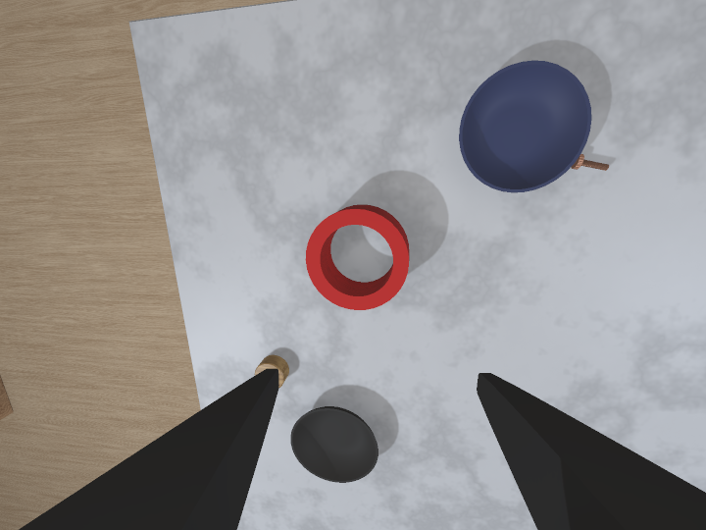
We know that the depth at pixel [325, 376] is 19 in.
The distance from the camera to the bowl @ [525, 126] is 13.8 in.
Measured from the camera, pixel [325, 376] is 19 in away.
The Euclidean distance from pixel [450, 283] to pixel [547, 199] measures 5.7 in.
